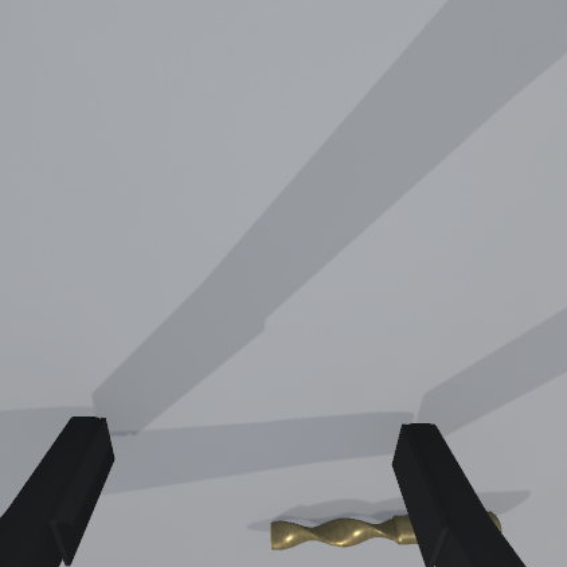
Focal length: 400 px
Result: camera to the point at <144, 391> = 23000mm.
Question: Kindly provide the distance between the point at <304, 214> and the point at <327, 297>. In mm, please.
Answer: Approx. 23mm.

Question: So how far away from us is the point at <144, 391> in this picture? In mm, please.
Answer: Roughly 115mm. The 23000mm figure must have the wrong number or unit.

